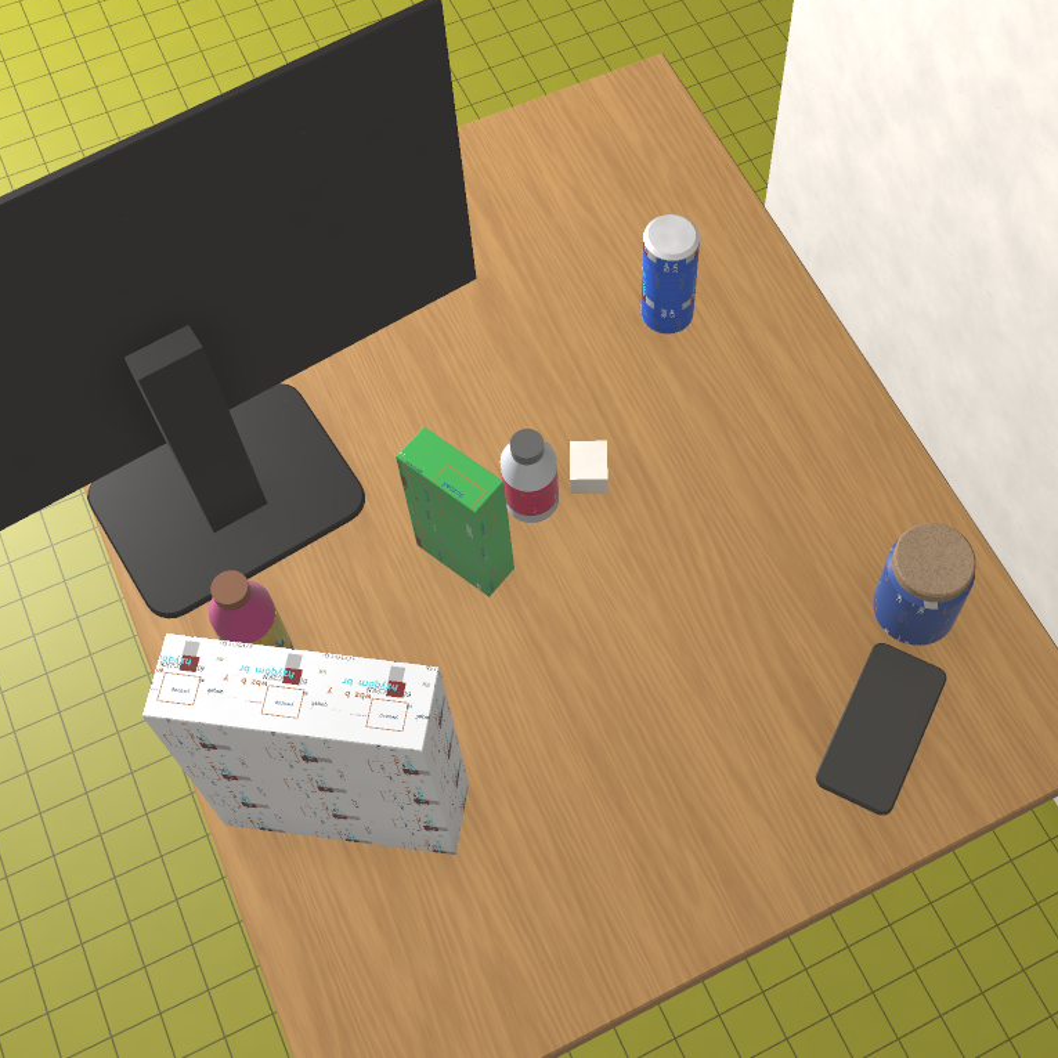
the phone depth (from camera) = 1.38 metres.
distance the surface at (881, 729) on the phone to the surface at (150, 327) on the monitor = 0.7 metres.
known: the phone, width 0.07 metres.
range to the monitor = 1.2 metres.
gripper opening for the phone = 0.07 metres.
